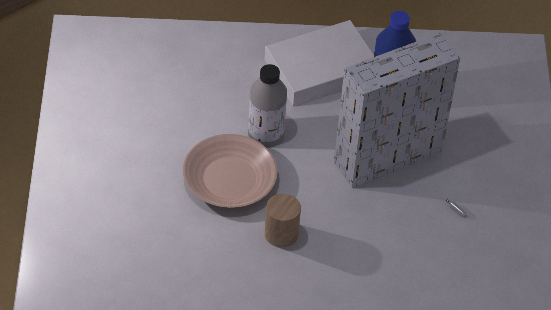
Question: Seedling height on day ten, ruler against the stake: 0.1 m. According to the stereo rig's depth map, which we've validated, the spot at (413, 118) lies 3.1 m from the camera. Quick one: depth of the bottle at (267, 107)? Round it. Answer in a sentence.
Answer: That's 3.1 m.

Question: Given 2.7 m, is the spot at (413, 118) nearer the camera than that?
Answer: No.

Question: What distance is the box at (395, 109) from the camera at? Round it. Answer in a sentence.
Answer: The depth is 3 m.

